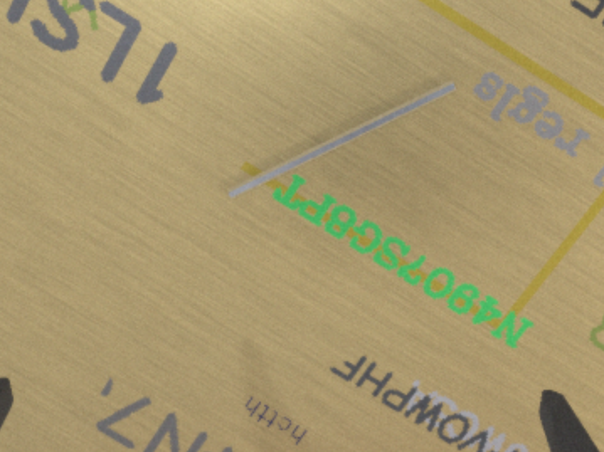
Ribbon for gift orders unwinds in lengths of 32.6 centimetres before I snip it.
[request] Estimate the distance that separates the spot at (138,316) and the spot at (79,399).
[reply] Straight line: 4 centimetres.
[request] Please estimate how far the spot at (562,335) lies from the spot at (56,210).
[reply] I'd say 16.9 centimetres.
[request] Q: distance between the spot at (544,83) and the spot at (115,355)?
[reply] That's roughly 16.7 centimetres.
